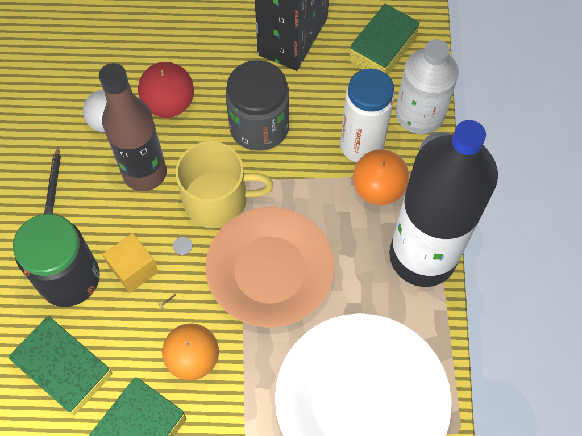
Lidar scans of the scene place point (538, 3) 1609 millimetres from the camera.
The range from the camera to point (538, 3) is 1609 millimetres.
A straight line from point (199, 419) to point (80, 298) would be 162 millimetres long.
